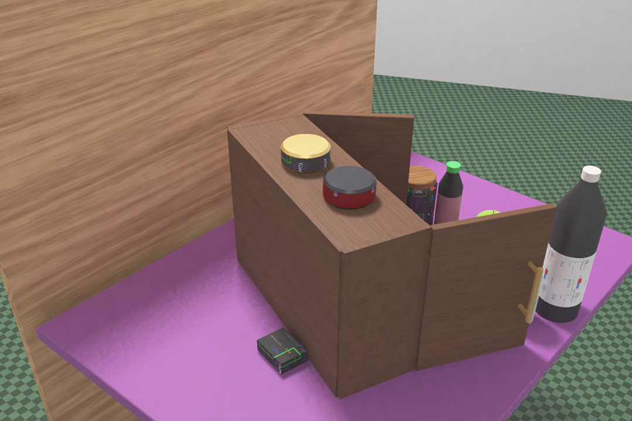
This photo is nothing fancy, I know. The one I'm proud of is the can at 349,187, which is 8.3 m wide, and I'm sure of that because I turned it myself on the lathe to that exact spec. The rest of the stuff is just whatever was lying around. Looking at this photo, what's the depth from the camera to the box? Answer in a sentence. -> The camera is 126.3 centimetres from the box.
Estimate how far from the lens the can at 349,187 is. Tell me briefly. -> Estimated at 110.9 centimetres.
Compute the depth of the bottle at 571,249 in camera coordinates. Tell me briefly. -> Close to 128.5 centimetres.
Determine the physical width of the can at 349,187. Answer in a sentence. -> It looks closer to 8.3 centimetres, so I'd double-check that 8.3 m.
